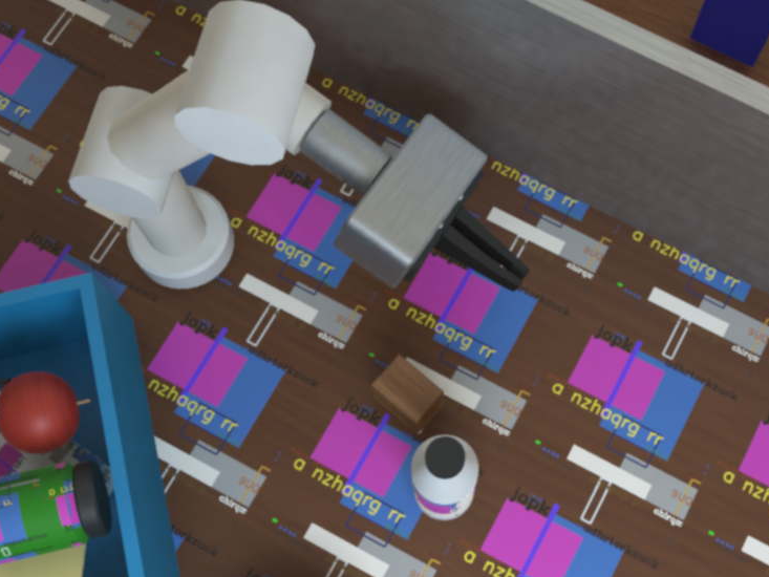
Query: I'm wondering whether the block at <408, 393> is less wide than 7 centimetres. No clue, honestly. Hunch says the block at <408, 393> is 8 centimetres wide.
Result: yes
